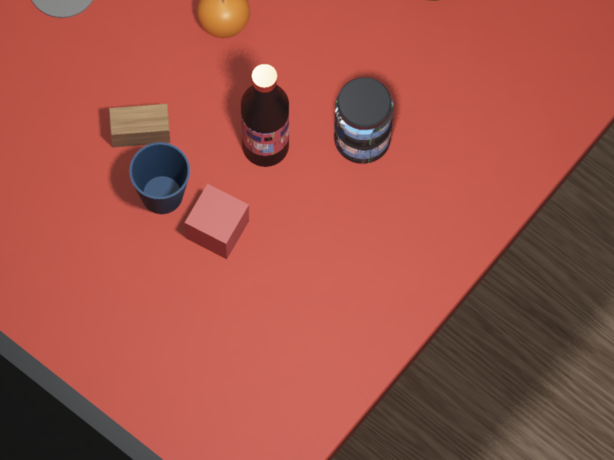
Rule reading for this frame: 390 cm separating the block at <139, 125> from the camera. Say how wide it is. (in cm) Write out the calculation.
Distance = 390.0 cm (your figure)
Edges: (138, 105), (141, 144)
Size in pixels = sqrt((141 - 138)**2 + (144 - 105)**2) = 39 px
Focal length ~ 3510 px
Actual size = distance * size in pixels / focal length = 390.0 * 39 / 3510 = 4.3 cm
